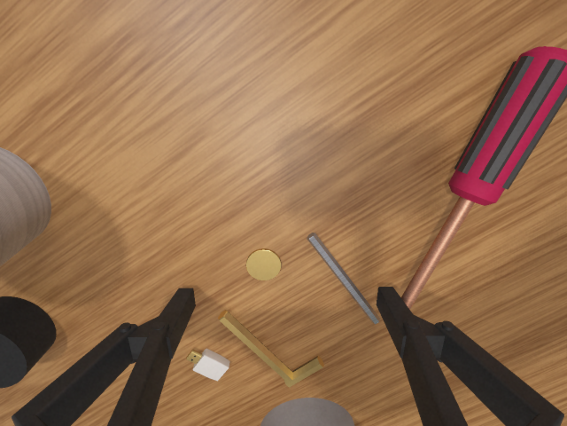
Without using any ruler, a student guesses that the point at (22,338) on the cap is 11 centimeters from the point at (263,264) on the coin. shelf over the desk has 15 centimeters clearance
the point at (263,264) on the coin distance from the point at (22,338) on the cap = 13 centimeters
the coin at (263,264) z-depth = 16 centimeters
